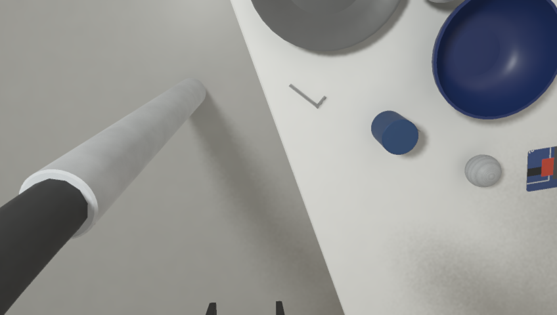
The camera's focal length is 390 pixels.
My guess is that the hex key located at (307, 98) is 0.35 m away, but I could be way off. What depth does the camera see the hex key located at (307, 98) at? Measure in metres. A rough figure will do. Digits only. 0.44
